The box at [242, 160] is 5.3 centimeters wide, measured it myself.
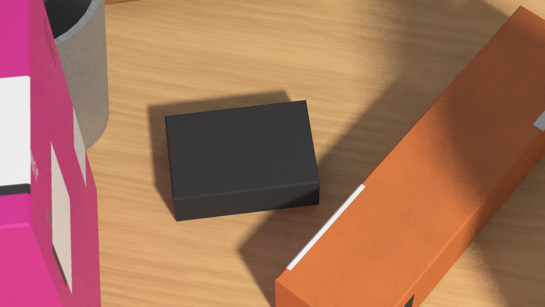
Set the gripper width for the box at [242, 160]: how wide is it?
5.3 centimeters
